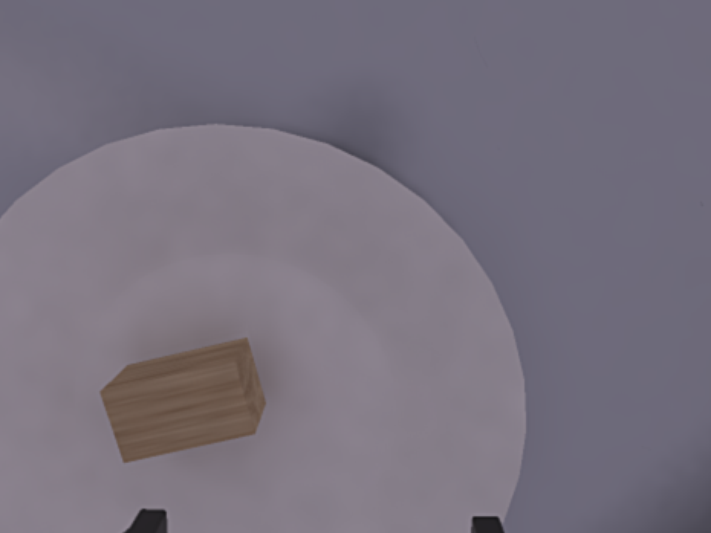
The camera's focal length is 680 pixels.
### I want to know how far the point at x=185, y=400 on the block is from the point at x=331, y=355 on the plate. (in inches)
About 2.5 inches.

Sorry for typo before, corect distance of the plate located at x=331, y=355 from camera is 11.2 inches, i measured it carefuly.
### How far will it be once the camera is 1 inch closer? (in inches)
10.2 inches.

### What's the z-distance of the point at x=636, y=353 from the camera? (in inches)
About 11.3 inches.

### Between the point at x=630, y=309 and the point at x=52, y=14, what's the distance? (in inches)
About 10.2 inches.

